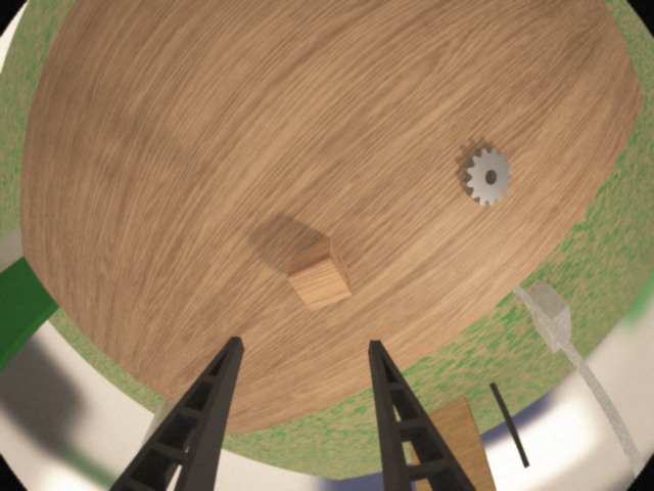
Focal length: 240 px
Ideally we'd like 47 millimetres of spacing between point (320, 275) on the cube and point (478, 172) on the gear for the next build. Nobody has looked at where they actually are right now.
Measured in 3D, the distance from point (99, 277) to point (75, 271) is 82 millimetres.
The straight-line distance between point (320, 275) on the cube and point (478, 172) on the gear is 155 millimetres.
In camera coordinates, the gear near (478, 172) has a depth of 165 millimetres.
